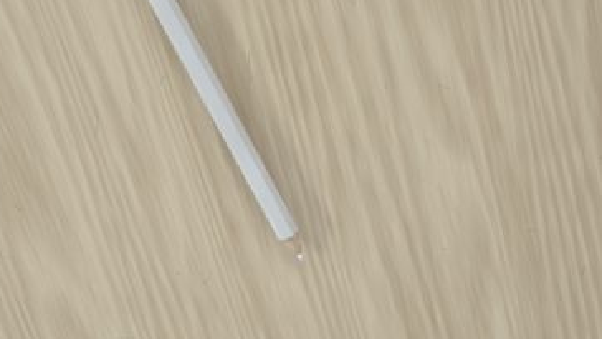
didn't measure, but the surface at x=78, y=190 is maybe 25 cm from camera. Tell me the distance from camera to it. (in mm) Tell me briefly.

Close to 229 mm.

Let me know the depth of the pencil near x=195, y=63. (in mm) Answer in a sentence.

The depth is 211 mm.

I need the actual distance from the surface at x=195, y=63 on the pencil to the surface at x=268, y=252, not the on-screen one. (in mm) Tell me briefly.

Close to 79 mm.

